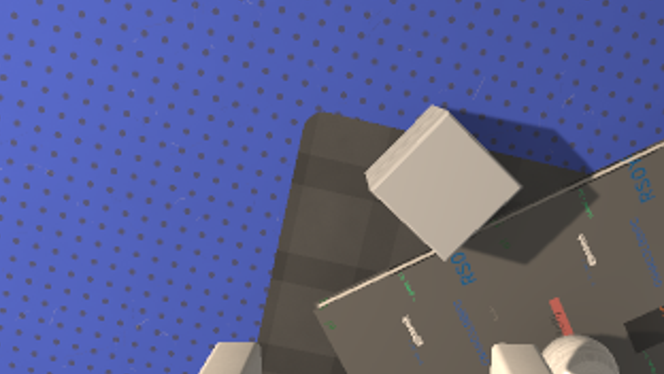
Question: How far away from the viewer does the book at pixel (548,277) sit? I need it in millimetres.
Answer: 312 mm

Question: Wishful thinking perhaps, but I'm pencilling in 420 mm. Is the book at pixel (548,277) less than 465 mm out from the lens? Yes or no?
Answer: Yes

